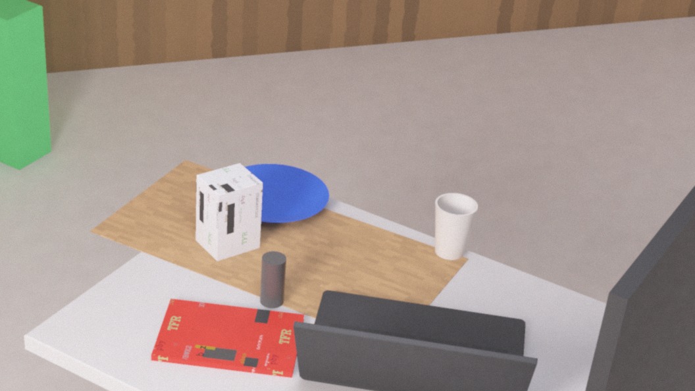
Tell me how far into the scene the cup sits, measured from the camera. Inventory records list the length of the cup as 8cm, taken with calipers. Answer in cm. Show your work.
Real size = 8.0 cm (given)
Endpoints: (454, 259), (457, 194)
Size in the image = √((457 - 454)² + (259 - 194)²) = 65 px
Focal length ≈ 1310 px
Distance = focal length · real size / size in the image = 1310 · 8.0 / 65 = 161.2 cm
